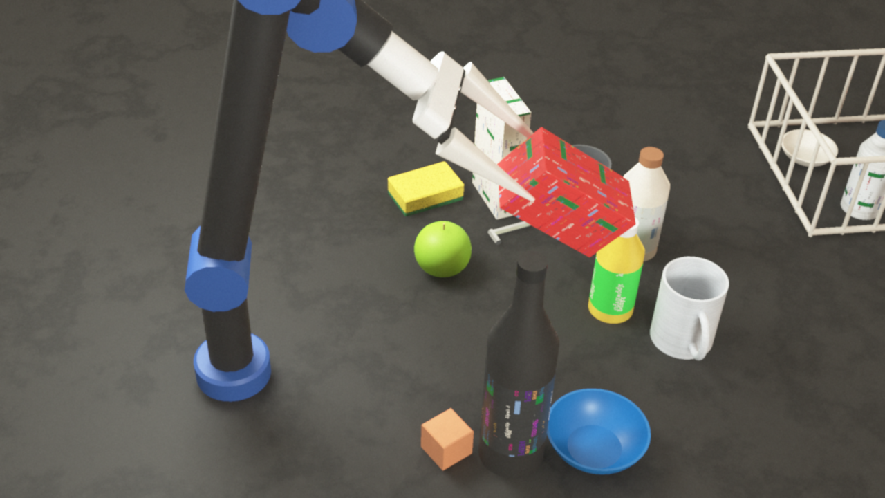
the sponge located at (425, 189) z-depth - 5 ft
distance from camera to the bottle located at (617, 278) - 5 ft
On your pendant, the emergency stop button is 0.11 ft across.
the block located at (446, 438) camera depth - 4 ft
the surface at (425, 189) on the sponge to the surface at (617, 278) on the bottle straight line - 1 ft
